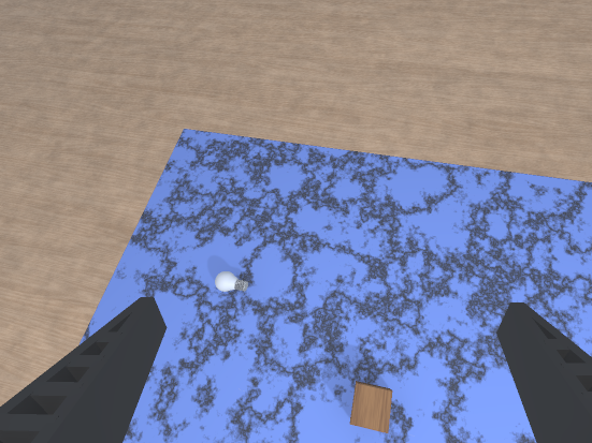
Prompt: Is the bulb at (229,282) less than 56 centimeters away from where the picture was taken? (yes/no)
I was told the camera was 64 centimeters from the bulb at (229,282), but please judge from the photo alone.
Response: Yes

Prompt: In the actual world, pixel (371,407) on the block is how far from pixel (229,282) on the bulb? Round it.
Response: 20 centimeters

